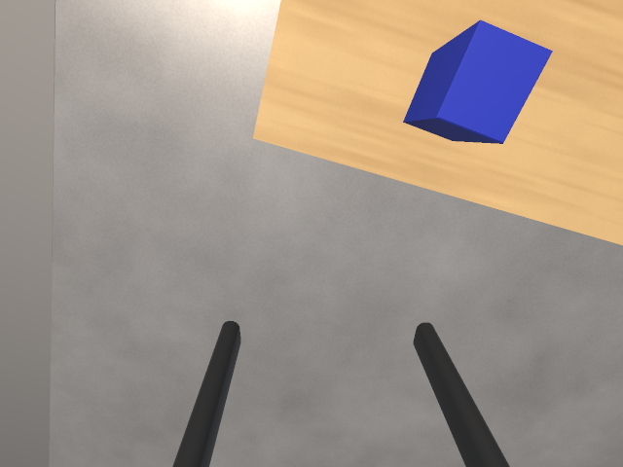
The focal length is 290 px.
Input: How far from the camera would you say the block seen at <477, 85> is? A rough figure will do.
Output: 0.08 metres.
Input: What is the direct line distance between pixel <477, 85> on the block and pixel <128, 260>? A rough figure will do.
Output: 0.16 metres.
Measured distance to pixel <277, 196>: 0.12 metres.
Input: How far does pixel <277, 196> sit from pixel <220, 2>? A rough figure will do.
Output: 0.07 metres.
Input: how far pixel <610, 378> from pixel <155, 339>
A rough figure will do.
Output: 0.23 metres.
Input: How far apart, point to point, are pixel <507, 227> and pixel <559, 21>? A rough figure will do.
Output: 0.07 metres.
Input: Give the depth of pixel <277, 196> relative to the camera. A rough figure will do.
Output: 0.12 metres.
